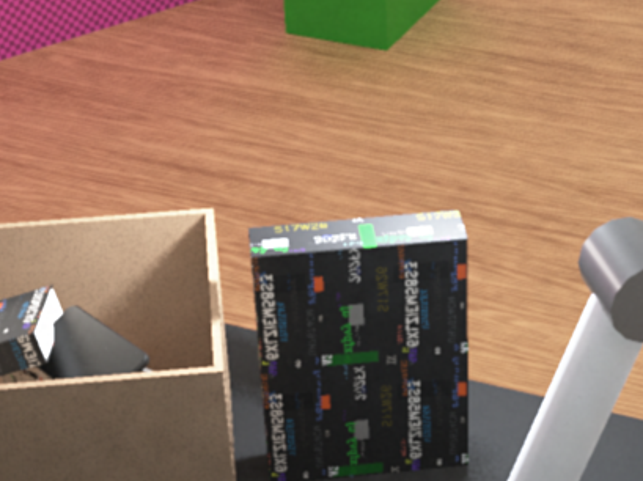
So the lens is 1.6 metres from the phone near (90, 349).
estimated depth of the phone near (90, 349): 1.6 metres
